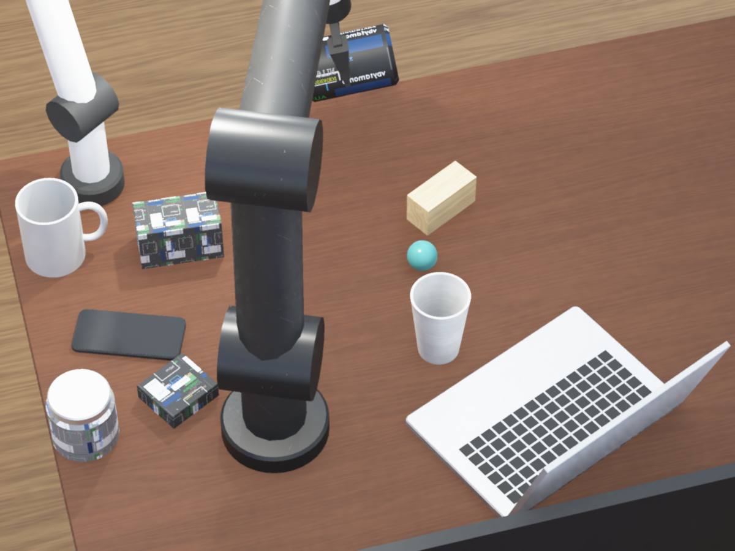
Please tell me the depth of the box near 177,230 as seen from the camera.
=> 3.11 m
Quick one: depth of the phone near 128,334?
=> 3.07 m
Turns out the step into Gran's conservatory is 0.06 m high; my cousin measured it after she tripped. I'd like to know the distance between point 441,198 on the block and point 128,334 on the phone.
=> 0.48 m
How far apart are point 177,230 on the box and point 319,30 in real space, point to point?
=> 0.47 m
